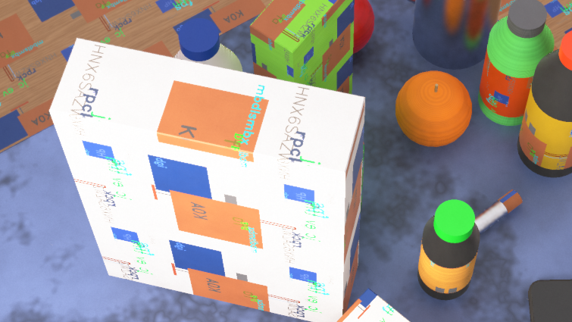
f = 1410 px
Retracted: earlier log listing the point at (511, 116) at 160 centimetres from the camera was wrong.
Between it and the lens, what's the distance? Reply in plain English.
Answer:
Roughly 119.8 centimetres.
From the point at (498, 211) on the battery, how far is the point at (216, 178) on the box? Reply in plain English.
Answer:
~31.5 centimetres
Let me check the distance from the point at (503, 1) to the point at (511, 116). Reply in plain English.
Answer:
The distance is about 120.9 centimetres.
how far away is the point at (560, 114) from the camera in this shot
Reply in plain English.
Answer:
I'd say 109.4 centimetres.
